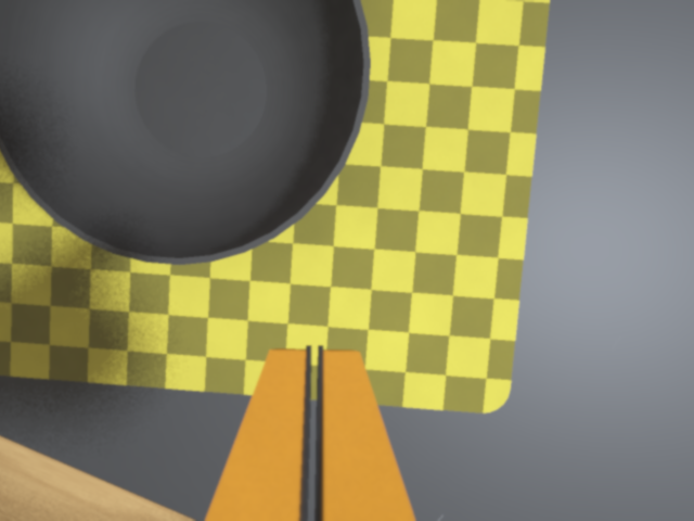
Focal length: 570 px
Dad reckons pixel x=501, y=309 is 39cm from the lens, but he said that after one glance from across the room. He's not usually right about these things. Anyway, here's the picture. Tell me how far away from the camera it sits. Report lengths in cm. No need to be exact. 31cm
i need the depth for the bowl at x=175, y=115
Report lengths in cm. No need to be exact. 30cm
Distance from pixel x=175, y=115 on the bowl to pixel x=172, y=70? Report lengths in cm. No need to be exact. 2cm
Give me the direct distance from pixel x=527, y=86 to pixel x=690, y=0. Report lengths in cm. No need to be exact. 9cm
